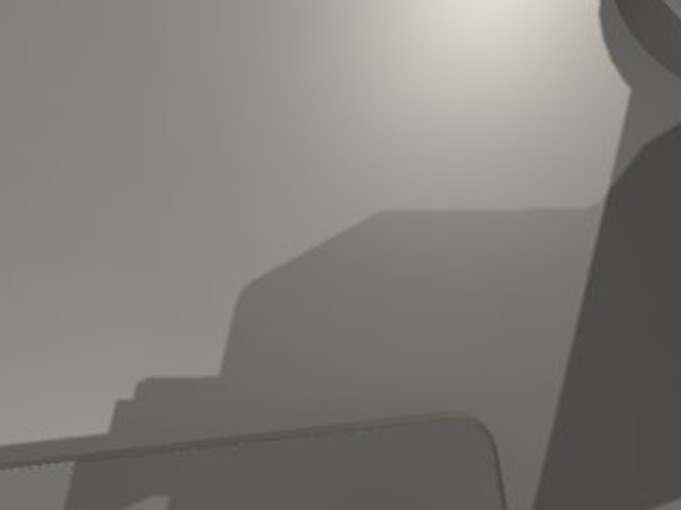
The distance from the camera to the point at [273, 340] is 16 centimetres.
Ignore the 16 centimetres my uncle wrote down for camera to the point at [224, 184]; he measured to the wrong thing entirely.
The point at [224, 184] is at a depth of 17 centimetres.
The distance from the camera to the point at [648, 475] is 15 centimetres.
